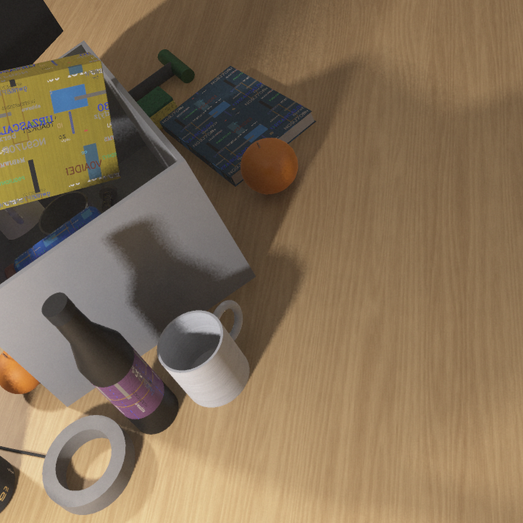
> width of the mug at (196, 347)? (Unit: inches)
3.6
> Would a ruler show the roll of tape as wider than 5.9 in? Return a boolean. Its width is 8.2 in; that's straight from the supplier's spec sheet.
True
